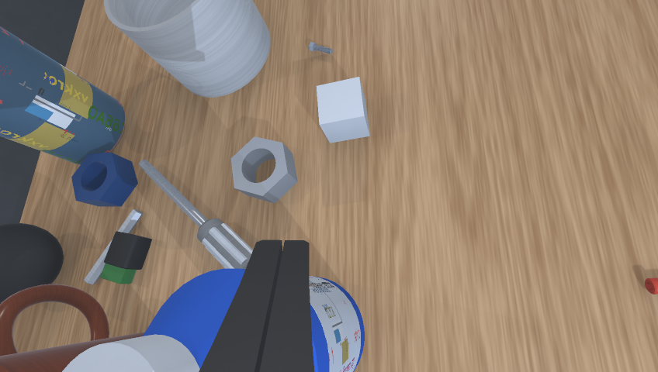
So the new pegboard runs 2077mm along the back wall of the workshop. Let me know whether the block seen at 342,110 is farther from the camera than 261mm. No
